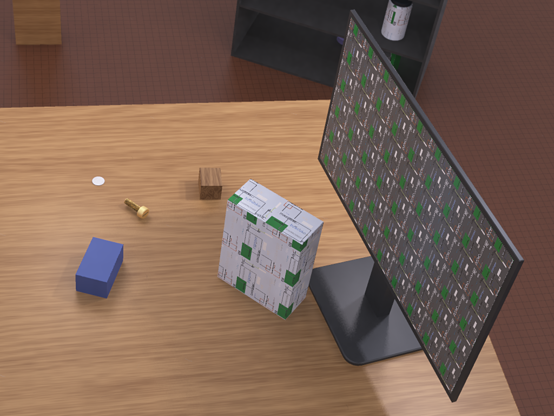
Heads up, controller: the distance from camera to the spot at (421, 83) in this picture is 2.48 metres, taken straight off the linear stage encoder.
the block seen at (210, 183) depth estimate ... 1.36 metres.
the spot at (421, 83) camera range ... 2.48 metres.
